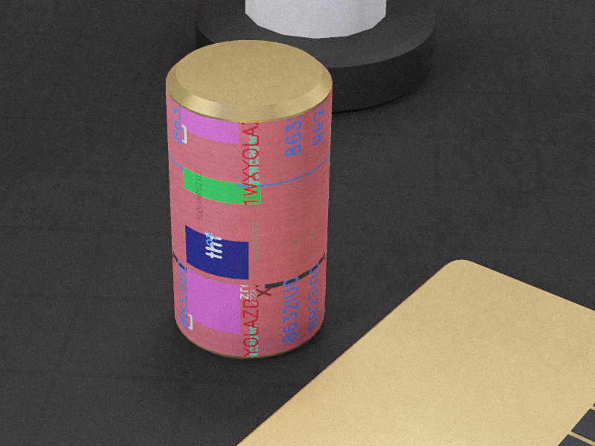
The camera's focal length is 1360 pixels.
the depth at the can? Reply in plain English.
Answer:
It's 0.53m away.
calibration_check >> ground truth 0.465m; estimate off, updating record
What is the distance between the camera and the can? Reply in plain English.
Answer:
The camera is 0.465m from the can.
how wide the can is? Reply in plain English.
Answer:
0.056m wide.
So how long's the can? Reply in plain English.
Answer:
0.117m end to end.
